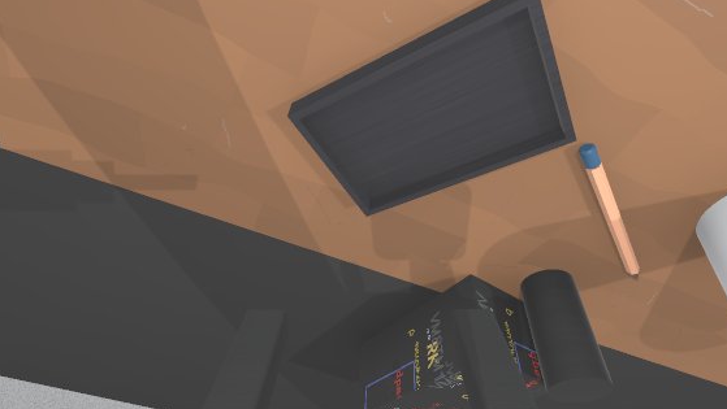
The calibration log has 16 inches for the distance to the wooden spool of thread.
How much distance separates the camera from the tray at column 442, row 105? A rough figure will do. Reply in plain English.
The tray at column 442, row 105 is at a depth of 7 inches.
